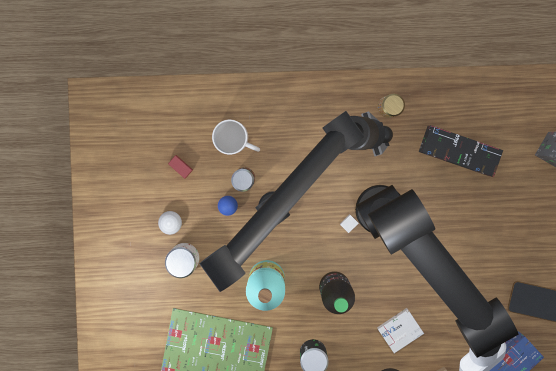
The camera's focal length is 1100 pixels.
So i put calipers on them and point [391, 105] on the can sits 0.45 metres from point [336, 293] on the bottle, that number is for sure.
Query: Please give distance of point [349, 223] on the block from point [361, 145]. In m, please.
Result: 0.54 metres
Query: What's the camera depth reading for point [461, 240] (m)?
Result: 2.67 metres
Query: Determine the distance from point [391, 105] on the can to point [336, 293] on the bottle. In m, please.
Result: 0.45 metres
